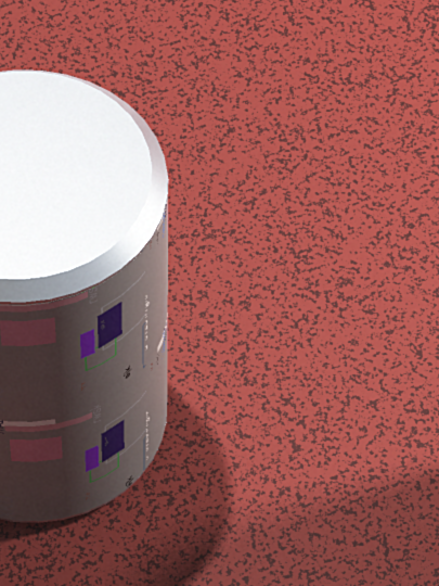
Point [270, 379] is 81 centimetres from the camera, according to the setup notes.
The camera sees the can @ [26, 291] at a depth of 68.4 centimetres.
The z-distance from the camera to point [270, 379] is 81 centimetres.
